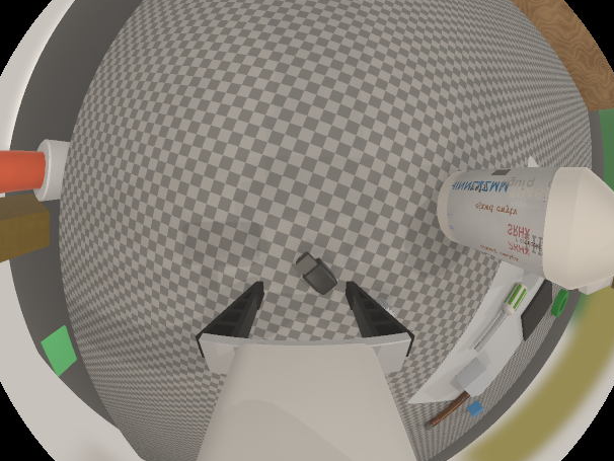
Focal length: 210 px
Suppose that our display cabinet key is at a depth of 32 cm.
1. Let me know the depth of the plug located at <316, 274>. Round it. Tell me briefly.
Close to 15 cm.
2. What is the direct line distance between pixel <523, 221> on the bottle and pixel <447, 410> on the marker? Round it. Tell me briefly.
About 37 cm, straight-line.
